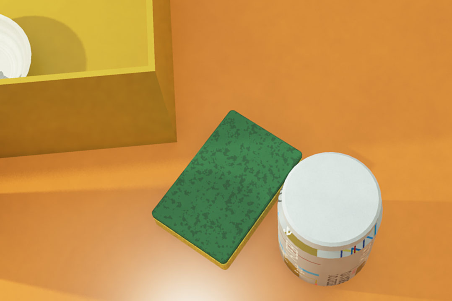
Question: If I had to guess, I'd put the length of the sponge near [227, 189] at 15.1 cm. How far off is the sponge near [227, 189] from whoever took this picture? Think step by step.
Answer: True span ≈ 10.5 cm
Opposite edges: (186, 244), (267, 131)
Span in the image = √((267 − 186)² + (244 − 131)²) = 139 px
Focal length ≈ 810 px
Distance from the camera = focal length × true span ÷ span in the image = 810 × 10.5 ÷ 139 = 61.2 cm
